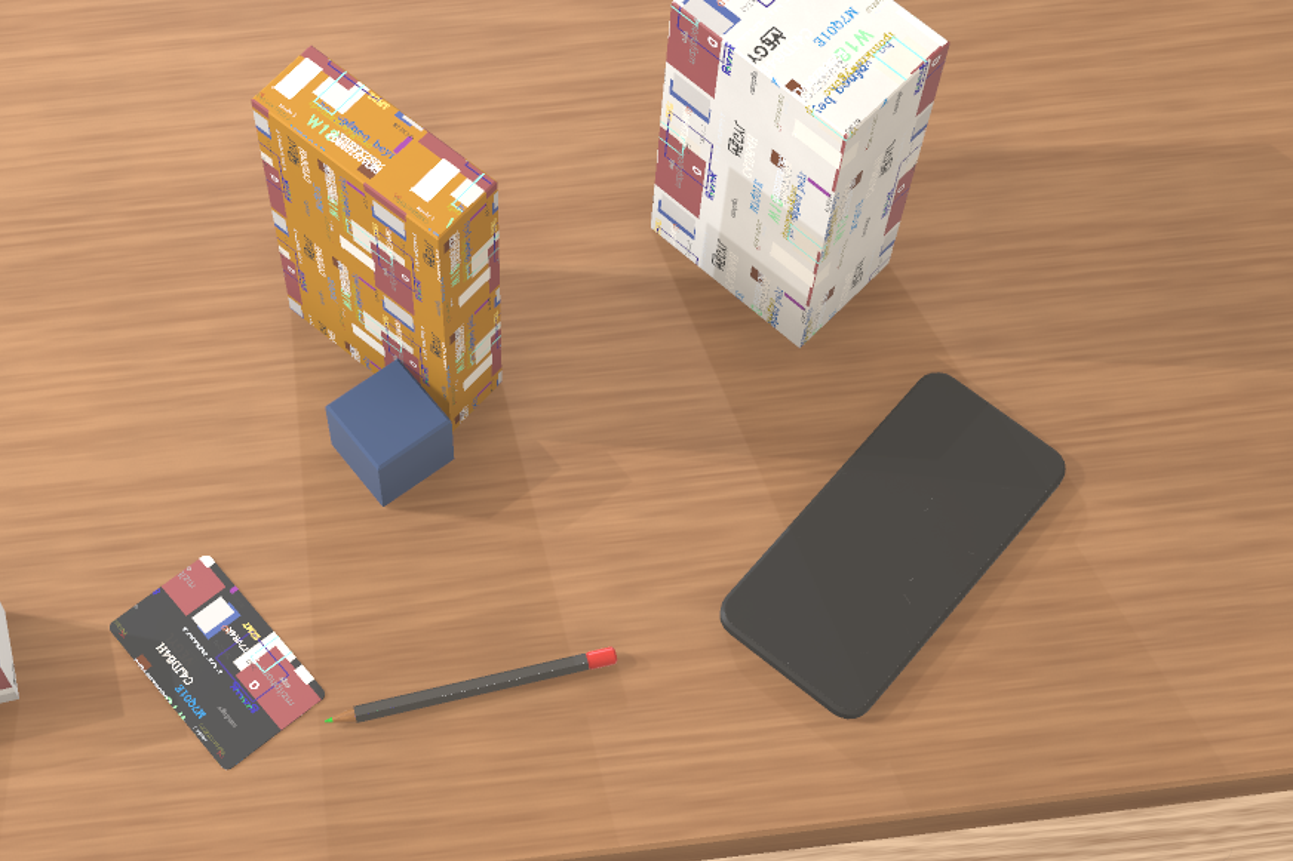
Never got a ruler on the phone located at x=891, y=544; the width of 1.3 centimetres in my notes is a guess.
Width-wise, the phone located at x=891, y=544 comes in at 7.7 centimetres.
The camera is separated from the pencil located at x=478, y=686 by 96.1 centimetres.
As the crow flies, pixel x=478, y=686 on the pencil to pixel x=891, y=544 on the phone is 19.1 centimetres.
